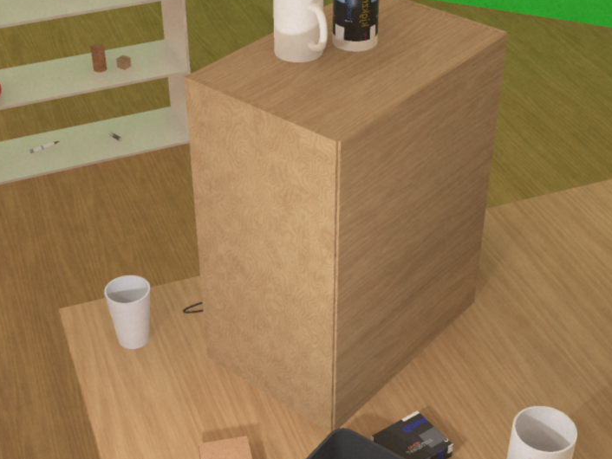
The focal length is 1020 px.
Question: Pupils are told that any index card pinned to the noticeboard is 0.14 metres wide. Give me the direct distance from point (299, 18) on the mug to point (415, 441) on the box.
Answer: 0.62 metres

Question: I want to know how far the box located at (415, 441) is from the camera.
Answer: 1.45 metres

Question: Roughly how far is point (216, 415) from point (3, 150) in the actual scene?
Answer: 2.16 metres

